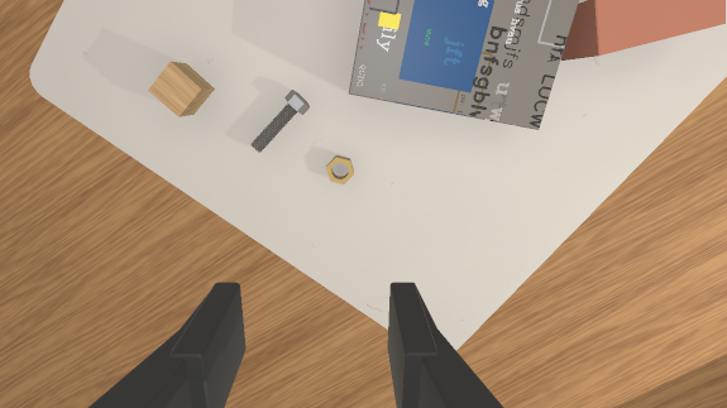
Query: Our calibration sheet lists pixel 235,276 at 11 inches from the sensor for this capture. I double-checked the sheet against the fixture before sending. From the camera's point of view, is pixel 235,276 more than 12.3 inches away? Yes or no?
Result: no
